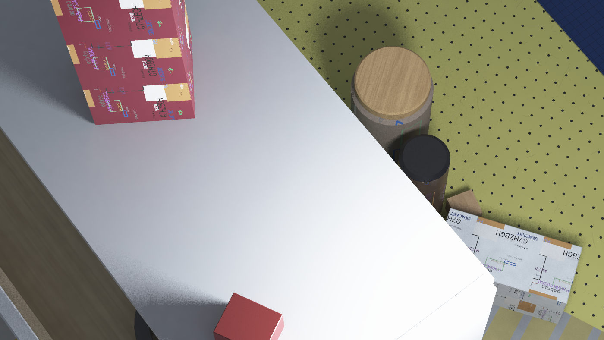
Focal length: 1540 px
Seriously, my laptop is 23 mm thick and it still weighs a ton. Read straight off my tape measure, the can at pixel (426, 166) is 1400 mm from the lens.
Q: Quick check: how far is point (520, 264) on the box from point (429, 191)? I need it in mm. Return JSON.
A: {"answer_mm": 108}
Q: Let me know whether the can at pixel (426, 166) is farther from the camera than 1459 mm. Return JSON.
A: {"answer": false}
